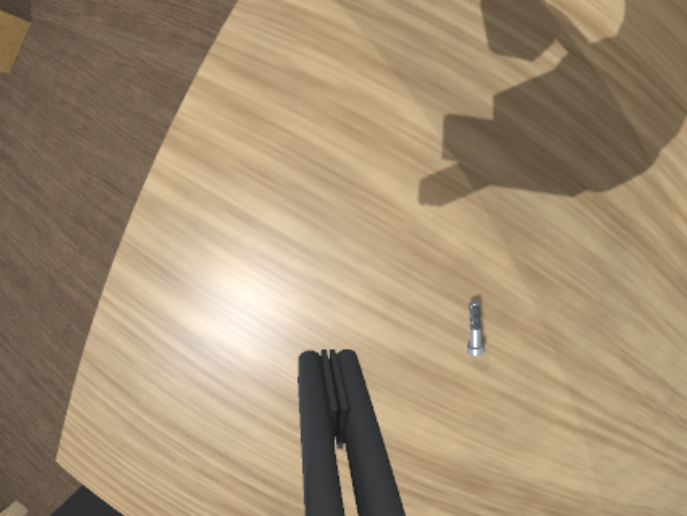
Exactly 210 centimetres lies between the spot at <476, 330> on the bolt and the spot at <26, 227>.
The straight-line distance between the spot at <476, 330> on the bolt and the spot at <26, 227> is 210 centimetres.
